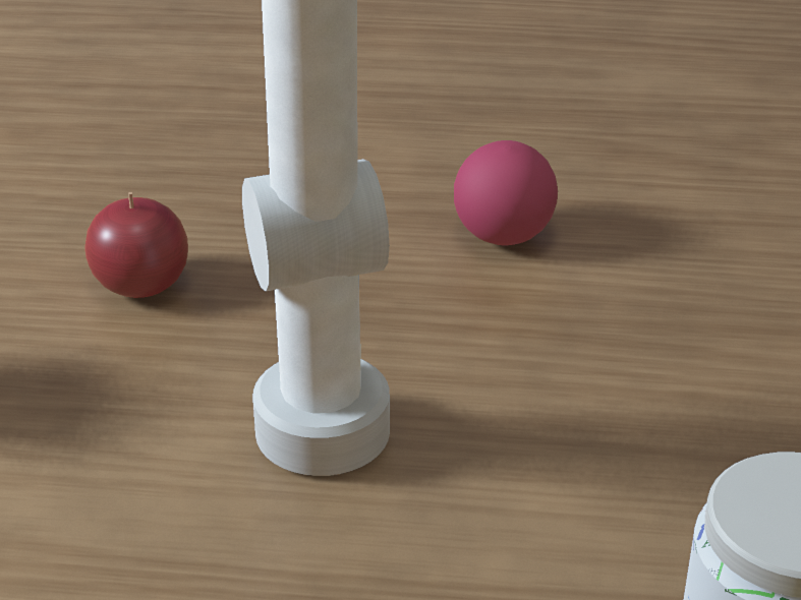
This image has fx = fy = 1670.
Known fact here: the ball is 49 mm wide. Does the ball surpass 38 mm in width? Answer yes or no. yes
